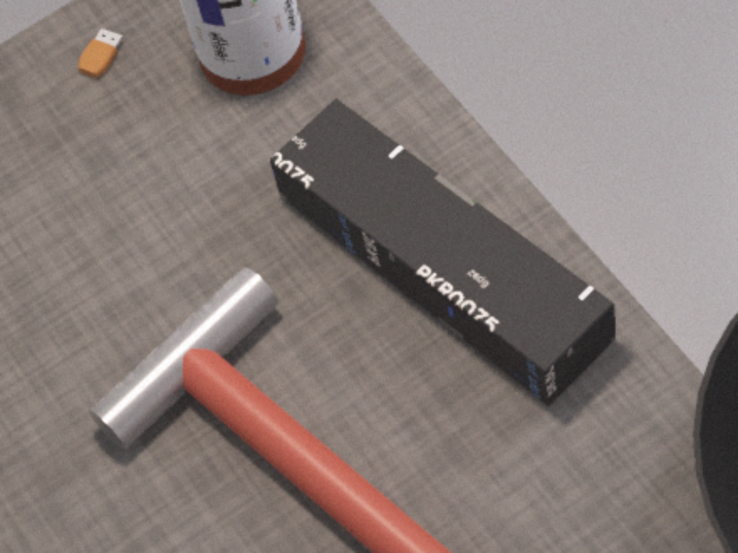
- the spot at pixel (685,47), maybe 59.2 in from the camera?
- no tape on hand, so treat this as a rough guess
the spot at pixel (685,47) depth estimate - 45.6 in
